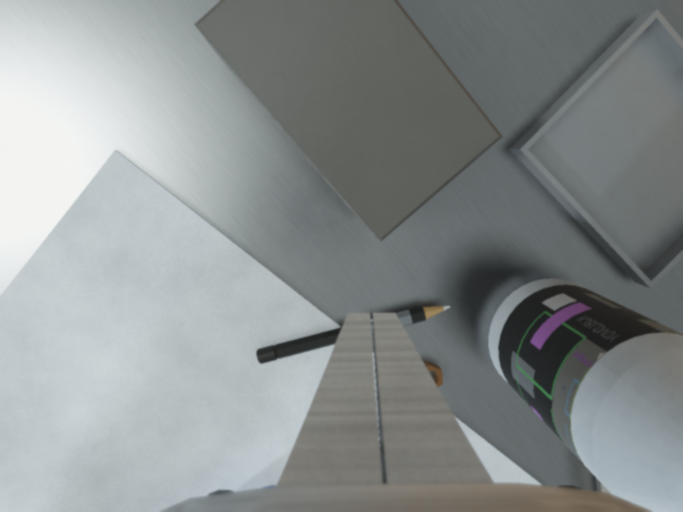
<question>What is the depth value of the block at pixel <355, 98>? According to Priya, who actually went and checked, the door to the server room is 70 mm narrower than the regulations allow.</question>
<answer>208 mm</answer>
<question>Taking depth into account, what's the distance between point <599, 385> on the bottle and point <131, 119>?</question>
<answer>228 mm</answer>
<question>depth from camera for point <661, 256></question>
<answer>310 mm</answer>
